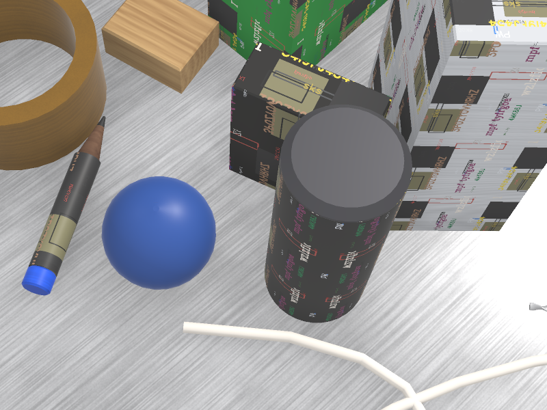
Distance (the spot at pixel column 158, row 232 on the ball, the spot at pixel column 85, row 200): 73 millimeters
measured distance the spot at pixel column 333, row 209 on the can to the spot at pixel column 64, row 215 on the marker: 178 millimeters
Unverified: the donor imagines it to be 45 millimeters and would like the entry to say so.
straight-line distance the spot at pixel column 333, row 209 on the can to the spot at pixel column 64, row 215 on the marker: 178 millimeters
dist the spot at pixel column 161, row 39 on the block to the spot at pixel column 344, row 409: 225 millimeters
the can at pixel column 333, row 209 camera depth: 351 millimeters
